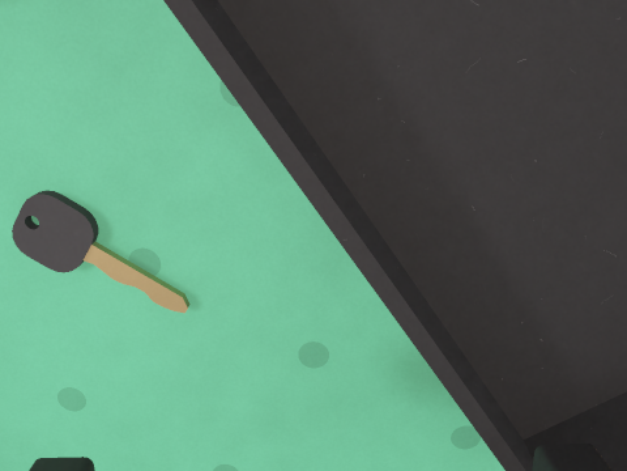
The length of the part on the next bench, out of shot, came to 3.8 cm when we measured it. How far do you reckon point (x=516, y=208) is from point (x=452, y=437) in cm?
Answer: 7.8 cm
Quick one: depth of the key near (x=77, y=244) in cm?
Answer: 14.2 cm
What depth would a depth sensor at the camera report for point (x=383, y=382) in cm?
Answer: 16 cm
